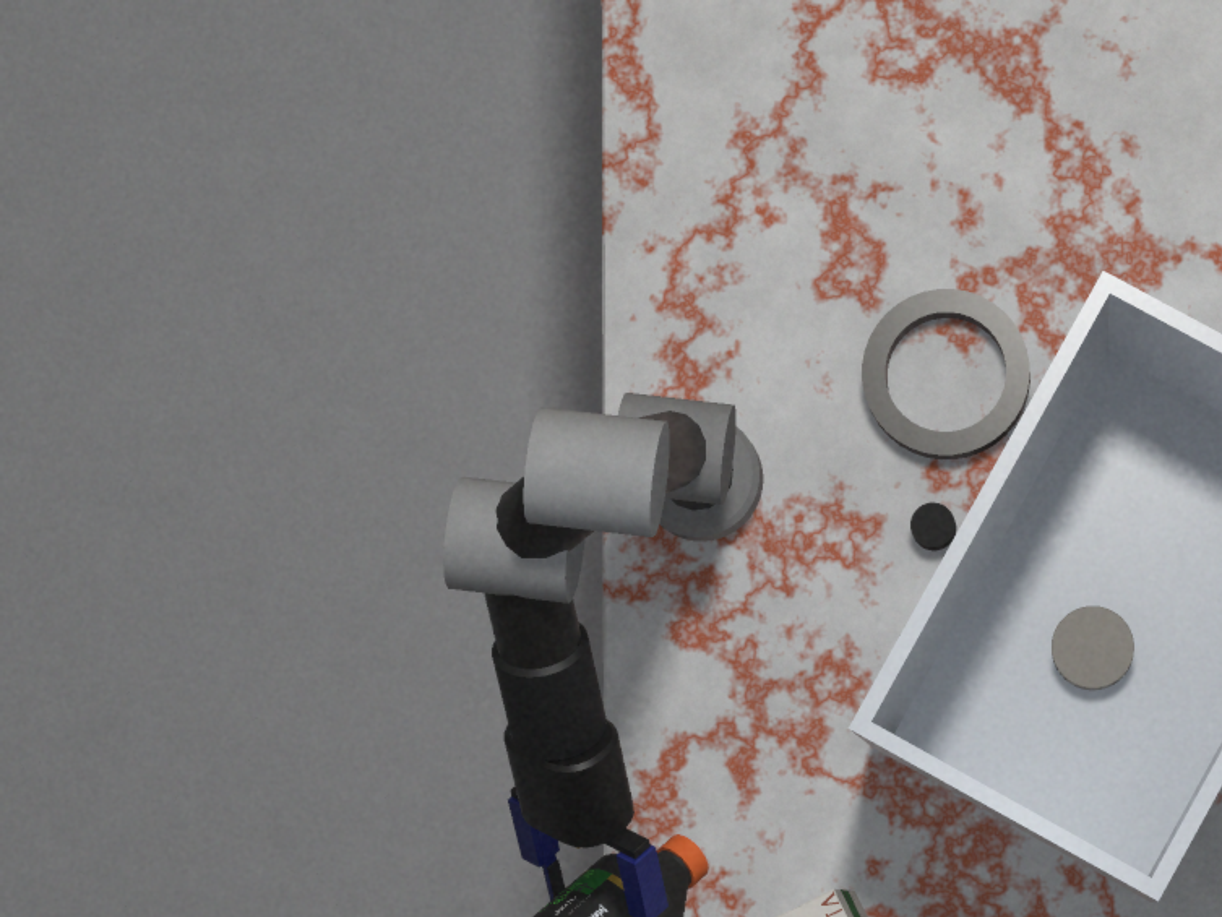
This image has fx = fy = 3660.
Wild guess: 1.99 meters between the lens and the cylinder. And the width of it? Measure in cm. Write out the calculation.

Depth ≈ 227.2 cm
Edges: (1052, 647), (1133, 647)
Span in the image = 1133 - 1052 = 81 px
Physical span = depth · span in the image / focal length = 227.2 · 81 / 3660 = 5.0 cm
